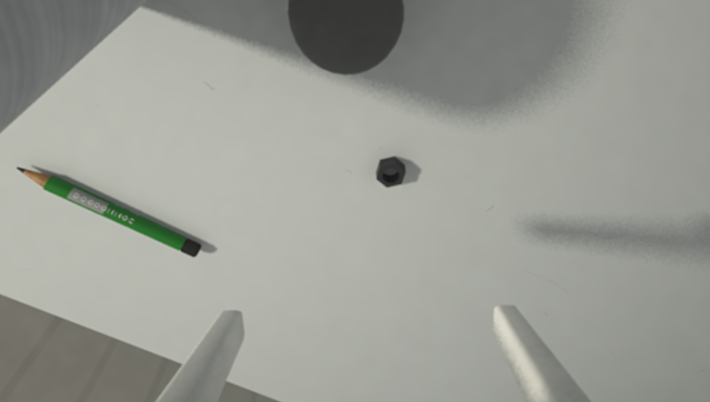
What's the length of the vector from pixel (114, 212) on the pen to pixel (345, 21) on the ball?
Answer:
~166 mm
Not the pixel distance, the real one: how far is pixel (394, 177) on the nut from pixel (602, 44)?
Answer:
104 mm or so.
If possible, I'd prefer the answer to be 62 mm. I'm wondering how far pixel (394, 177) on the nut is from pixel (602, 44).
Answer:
My estimate is 104 mm.
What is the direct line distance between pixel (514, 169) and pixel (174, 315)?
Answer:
I get 236 mm.
